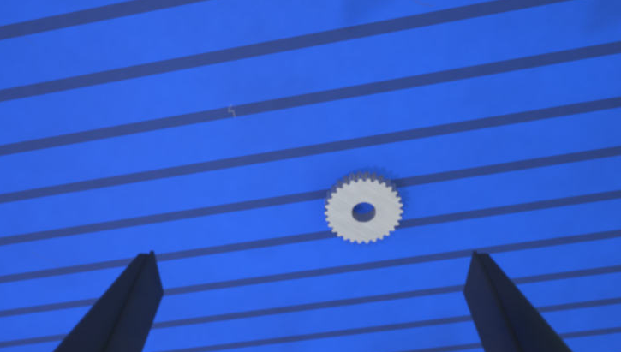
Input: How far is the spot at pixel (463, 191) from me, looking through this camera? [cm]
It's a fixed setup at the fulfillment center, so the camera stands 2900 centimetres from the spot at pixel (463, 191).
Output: It looks closer to 24.4 centimetres, so I'd double-check that 2900 centimetres.
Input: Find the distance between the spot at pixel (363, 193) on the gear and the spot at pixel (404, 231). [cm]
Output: Straight line: 4 centimetres.
